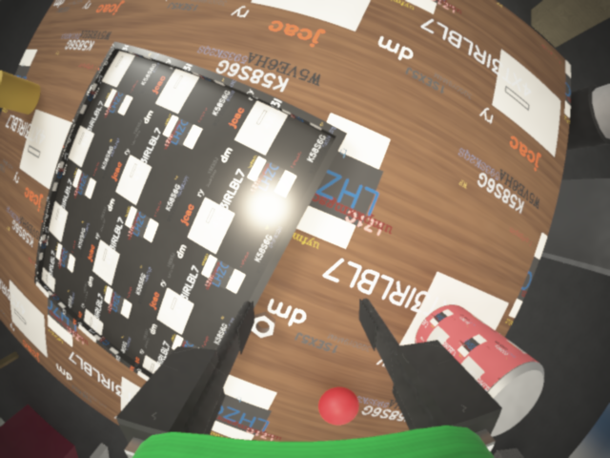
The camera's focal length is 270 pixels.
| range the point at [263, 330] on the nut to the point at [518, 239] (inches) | 10.9 |
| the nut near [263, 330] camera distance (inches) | 9 |
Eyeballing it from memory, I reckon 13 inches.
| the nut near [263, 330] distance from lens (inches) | 9 |
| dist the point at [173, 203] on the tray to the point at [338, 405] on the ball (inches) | 9.3 |
